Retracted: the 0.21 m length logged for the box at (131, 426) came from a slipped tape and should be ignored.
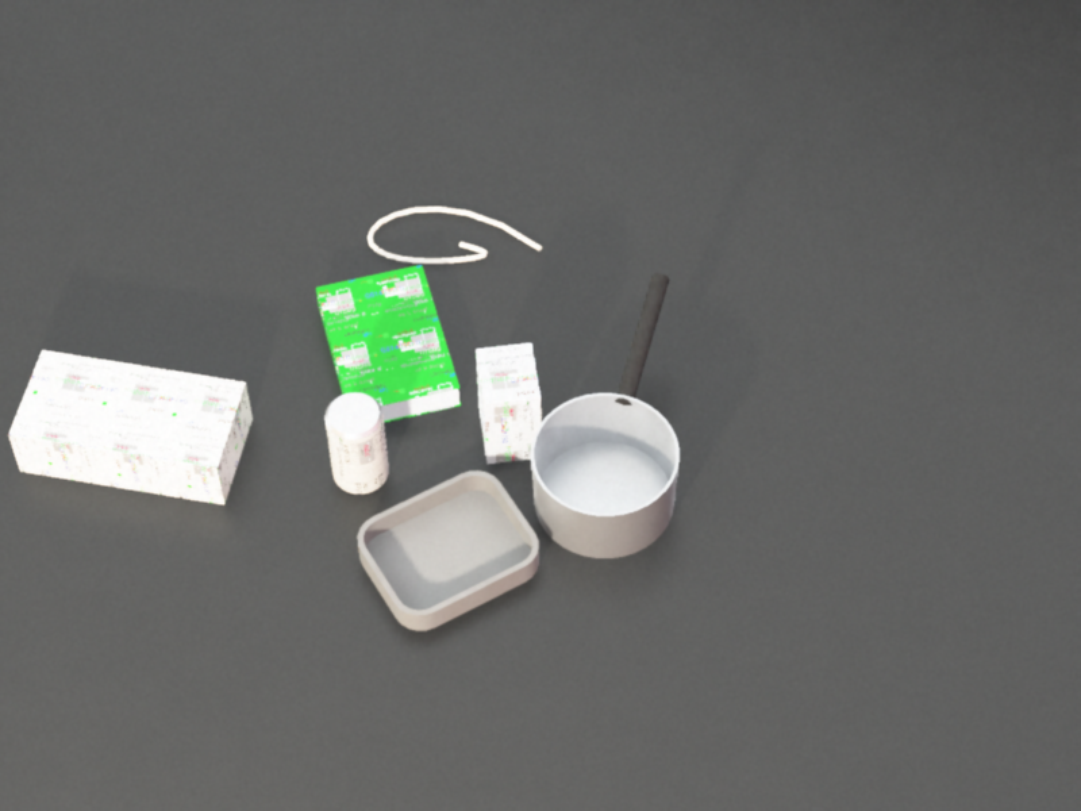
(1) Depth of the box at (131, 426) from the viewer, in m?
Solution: 2.82 m, roughly.
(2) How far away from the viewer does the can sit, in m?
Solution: Depth: 2.76 m.
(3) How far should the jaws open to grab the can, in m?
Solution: 0.06 m, roughly.
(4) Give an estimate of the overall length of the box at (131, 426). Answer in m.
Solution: Estimated 0.26 m.
